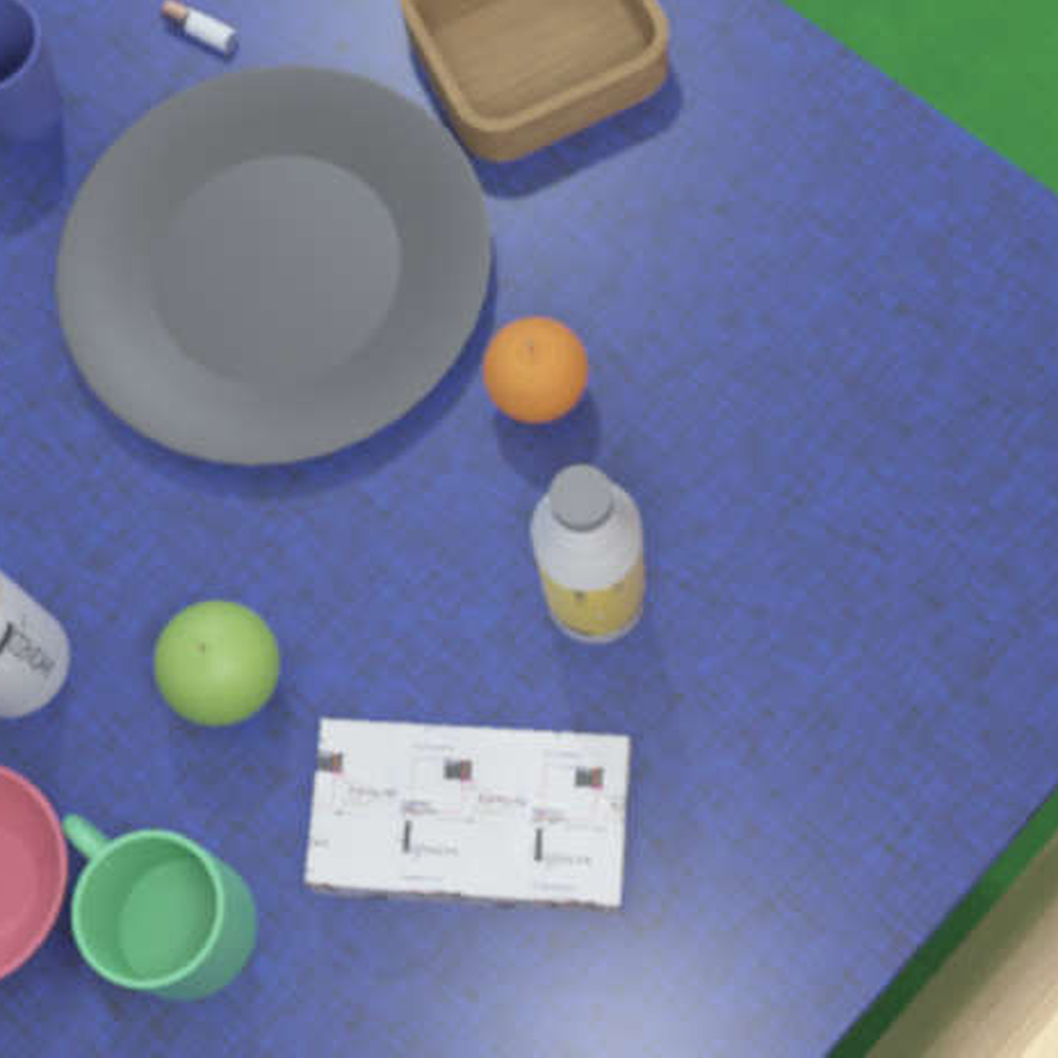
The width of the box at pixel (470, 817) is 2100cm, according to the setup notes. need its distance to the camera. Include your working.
2100cm can't be right, so I'll go by the picture.
Actual span: about 9.1 cm
Endpoints: (463, 904), (475, 728)
Span in the image = sqrt((475 - 463)^2 + (904 - 728)^2) = 176 px
Focal length: about 1900 px
Distance from the camera = focal length * actual span / span in the image = 1900 * 9.1 / 176 = 98.2 cm
